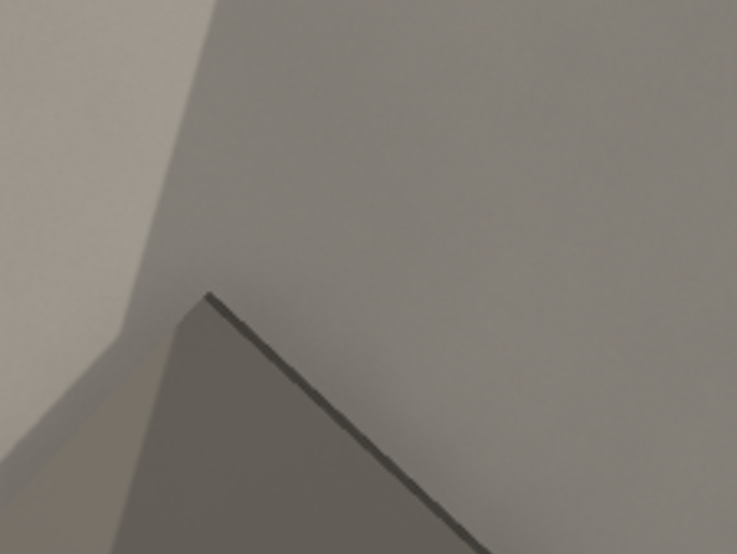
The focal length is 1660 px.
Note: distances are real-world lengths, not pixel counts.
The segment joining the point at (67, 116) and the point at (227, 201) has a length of 2 centimeters.
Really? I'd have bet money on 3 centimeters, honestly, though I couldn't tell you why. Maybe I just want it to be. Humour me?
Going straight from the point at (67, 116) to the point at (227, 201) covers 2 centimeters.
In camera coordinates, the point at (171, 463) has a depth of 20 centimeters.
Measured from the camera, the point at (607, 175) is 21 centimeters away.
